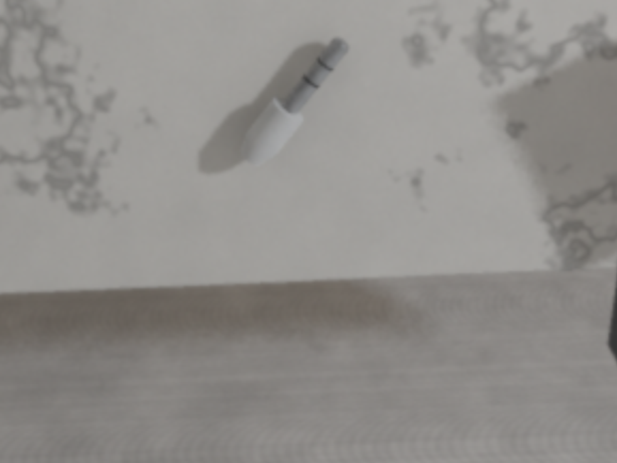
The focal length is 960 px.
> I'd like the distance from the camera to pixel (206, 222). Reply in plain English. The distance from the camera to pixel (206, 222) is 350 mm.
It's 350 mm, as stated.
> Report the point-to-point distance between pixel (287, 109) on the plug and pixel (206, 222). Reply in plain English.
Straight line: 57 mm.
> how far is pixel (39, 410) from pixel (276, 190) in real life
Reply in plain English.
389 mm
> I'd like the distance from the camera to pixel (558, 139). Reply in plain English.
The depth is 336 mm.
